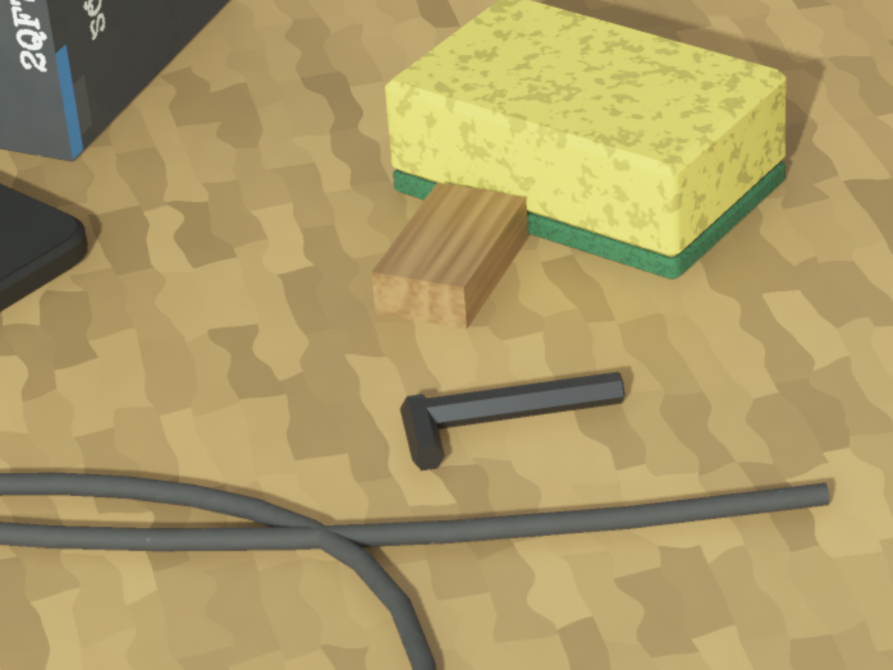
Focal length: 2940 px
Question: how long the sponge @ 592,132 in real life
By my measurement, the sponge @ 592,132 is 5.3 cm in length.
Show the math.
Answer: Actual size = 5.3 cm (given)
So the length is 5.3 cm.
